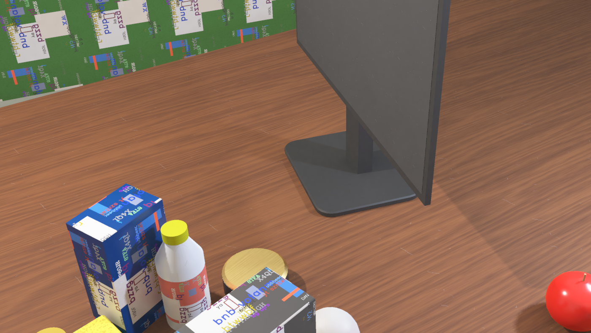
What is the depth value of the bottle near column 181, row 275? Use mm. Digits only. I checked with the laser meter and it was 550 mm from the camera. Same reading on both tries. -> 550
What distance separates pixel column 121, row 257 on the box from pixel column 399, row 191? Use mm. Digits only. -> 343
